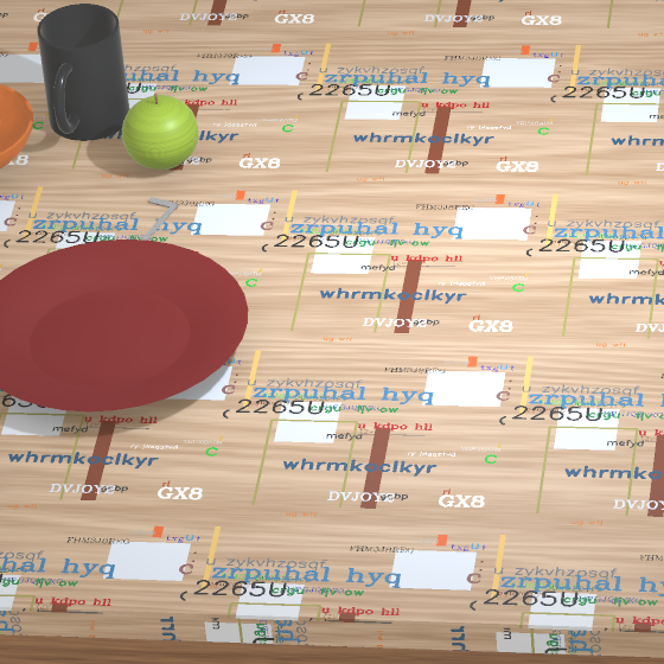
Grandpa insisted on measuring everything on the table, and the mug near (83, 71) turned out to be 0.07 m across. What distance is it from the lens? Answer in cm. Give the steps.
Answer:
Physical size ≈ 7.0 cm, as given
Edges: (44, 77), (124, 67)
Size in pixels = sqrt((124 - 44)^2 + (77 - 67)^2) = 81 px
Focal length ≈ 4540 px
Depth = focal length * physical size / size in pixels = 4540 * 7.0 / 81 = 392.3 cm
